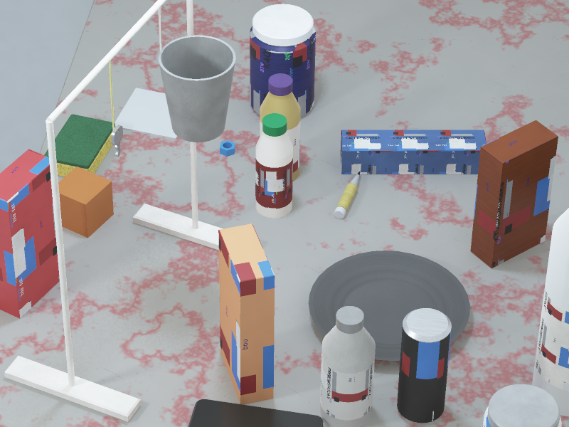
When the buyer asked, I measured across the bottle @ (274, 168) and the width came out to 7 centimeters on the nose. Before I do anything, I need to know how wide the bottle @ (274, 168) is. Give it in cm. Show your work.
Real size ~ 7.0 cm (your figure)
Answer: 7.0 cm
